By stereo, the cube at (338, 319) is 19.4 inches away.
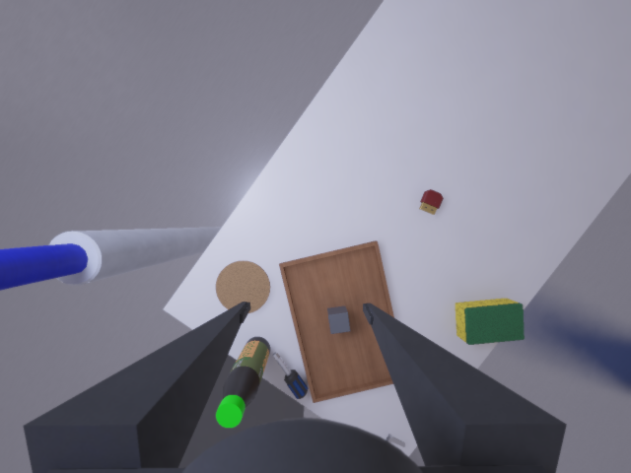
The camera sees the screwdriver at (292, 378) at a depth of 20.2 inches.
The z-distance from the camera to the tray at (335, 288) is 21 inches.
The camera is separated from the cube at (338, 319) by 19.4 inches.
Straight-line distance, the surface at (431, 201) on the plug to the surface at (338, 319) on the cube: 13.2 inches.
